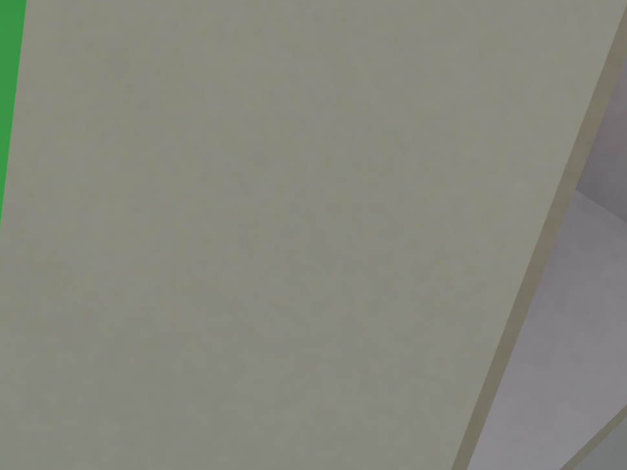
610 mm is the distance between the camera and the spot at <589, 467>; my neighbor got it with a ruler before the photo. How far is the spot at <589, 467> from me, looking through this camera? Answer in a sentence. The camera sees the spot at <589, 467> at a depth of 610 mm.
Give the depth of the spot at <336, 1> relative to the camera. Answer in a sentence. The camera sees the spot at <336, 1> at a depth of 354 mm.
